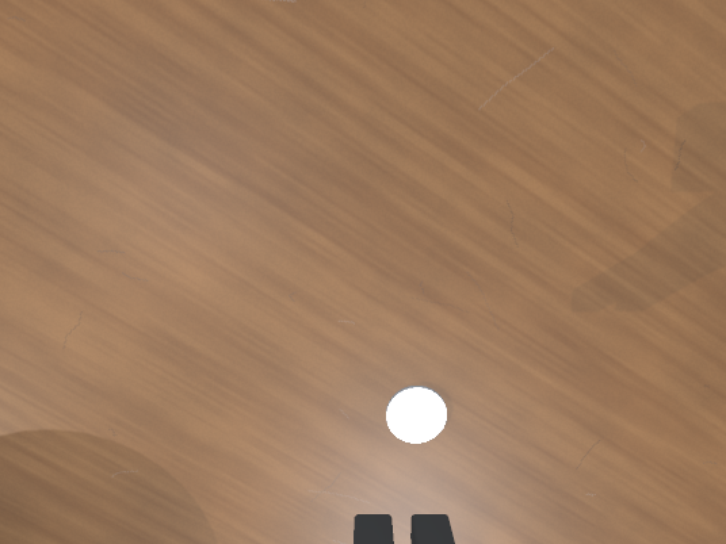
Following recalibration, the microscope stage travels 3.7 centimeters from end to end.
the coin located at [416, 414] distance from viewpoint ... 19.9 centimeters.
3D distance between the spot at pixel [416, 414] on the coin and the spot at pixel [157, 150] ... 13.5 centimeters.
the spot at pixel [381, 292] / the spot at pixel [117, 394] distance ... 10.9 centimeters.
